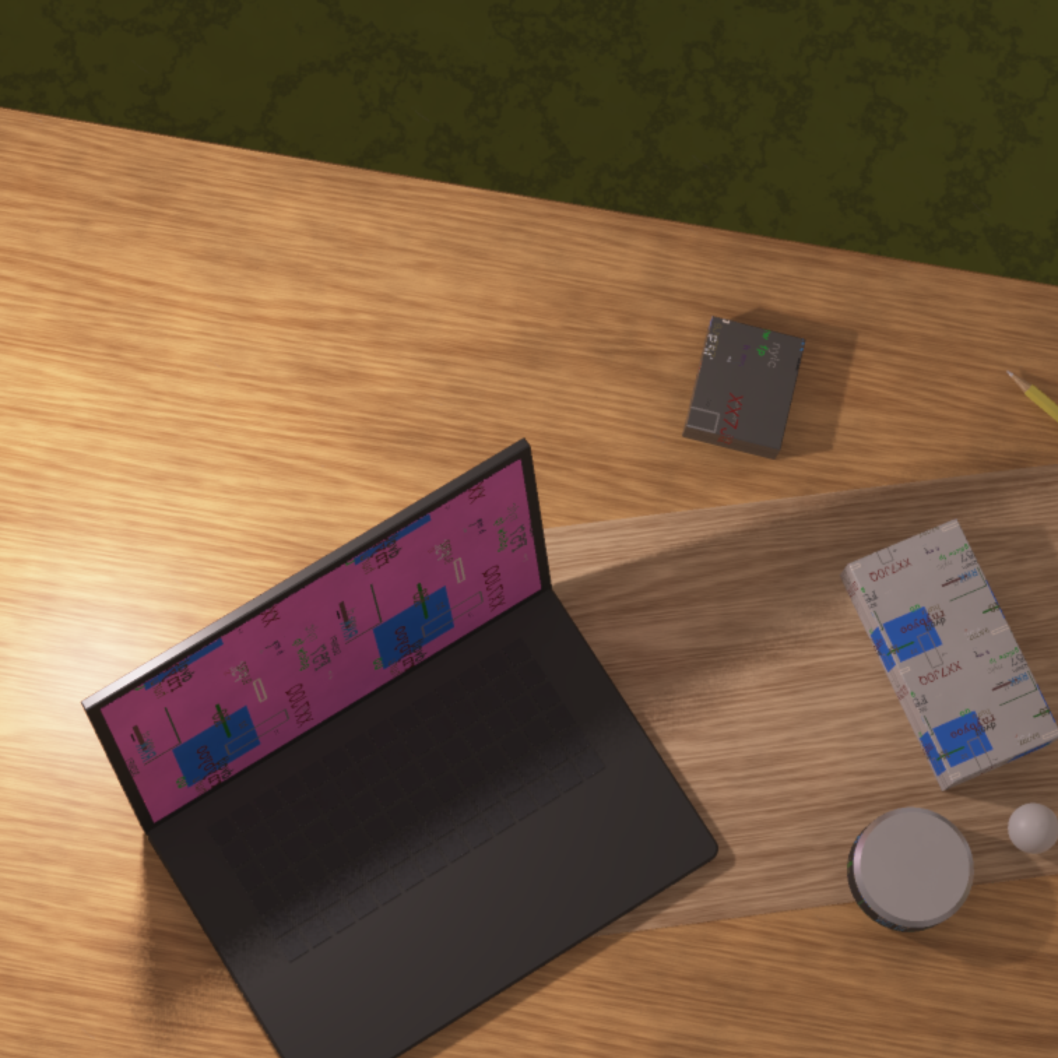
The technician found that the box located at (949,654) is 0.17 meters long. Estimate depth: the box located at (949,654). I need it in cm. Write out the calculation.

Real size ≈ 17.0 cm (from the question)
Edges: (897, 543), (1002, 764)
Size in pixels = √((1002 - 897)² + (764 - 543)²) = 245 px
Focal length ≈ 3090 px
Distance = focal length · real size / size in pixels = 3090 · 17.0 / 245 = 214.4 cm
